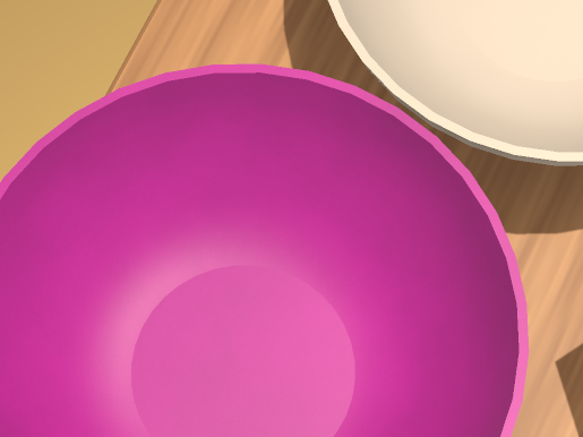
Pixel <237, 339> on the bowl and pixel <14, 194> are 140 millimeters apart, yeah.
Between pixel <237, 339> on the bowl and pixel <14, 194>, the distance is 140 millimeters.
